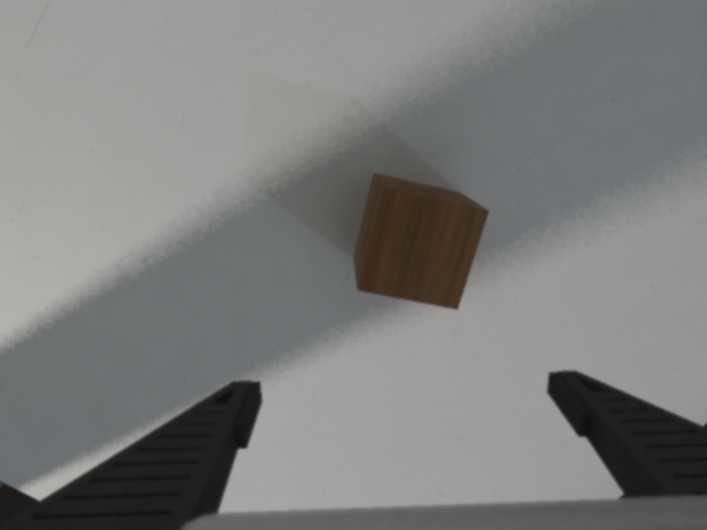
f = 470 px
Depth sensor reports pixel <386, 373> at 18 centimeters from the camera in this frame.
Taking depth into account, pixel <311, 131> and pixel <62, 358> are 12.2 centimeters apart.
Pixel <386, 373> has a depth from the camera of 18 centimeters.
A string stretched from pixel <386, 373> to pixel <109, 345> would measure 10.3 centimeters.
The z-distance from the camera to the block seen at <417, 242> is 13.2 centimeters.
